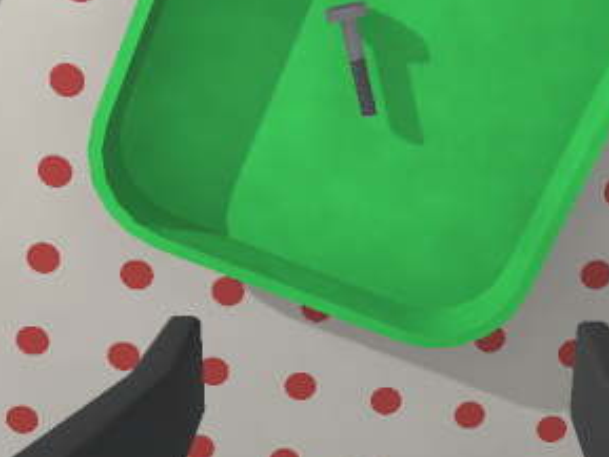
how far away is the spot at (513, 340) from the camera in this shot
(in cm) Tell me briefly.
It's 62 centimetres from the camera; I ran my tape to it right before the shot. The depth of the spot at (513, 340) is 62 centimetres.
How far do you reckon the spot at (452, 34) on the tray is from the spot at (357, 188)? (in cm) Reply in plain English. Straight-line distance, the spot at (452, 34) on the tray to the spot at (357, 188): 12 centimetres.
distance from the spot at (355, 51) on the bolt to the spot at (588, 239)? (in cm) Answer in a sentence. In the real scene, the spot at (355, 51) on the bolt and the spot at (588, 239) are separated by 21 centimetres, point to point.
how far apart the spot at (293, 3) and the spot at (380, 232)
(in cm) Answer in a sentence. The spot at (293, 3) and the spot at (380, 232) are 16 centimetres apart.
